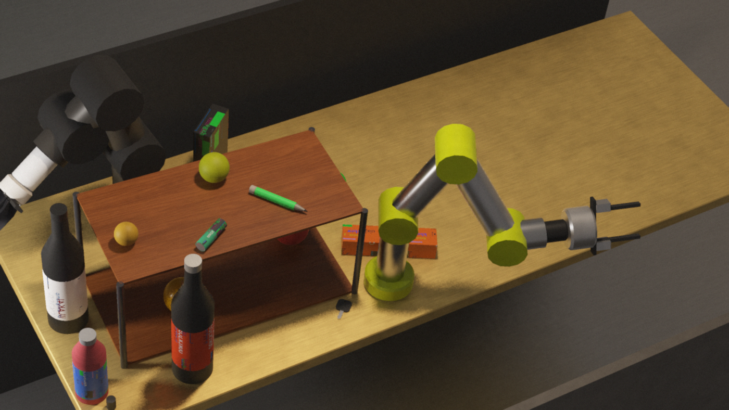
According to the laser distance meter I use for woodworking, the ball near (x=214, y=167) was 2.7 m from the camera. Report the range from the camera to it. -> Based on your figure, 2.7 m.
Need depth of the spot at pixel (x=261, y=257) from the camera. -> It's 2.92 m away.
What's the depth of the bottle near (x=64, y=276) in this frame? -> 2.64 m from the camera.
